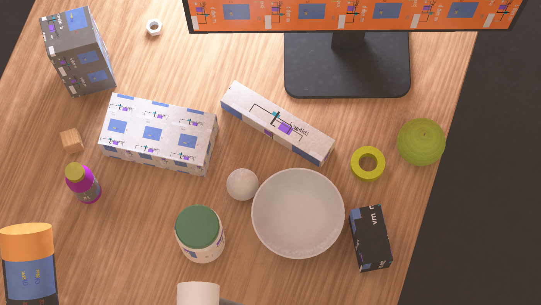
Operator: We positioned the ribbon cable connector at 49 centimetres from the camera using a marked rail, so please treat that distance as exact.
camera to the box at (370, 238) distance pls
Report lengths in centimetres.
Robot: ~158 centimetres.
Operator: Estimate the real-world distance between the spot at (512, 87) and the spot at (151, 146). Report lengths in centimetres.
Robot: ~130 centimetres.
